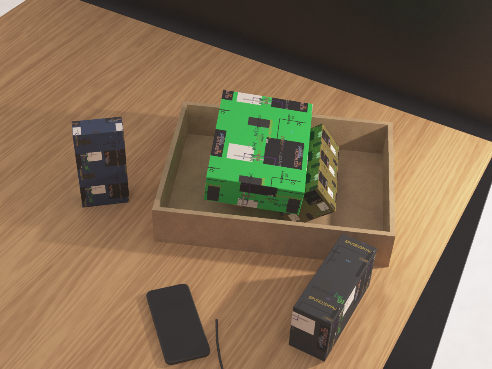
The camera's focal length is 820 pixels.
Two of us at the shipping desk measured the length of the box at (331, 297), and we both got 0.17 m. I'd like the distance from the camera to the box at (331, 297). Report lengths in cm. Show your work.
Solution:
Real span = 17.0 cm (given)
Edge pixels: (299, 349), (362, 242)
Span in pixels = sqrt((362 - 299)^2 + (349 - 242)^2) = 124 px
Depth = focal length * real span / span in pixels = 820 * 17.0 / 124 = 112.4 cm
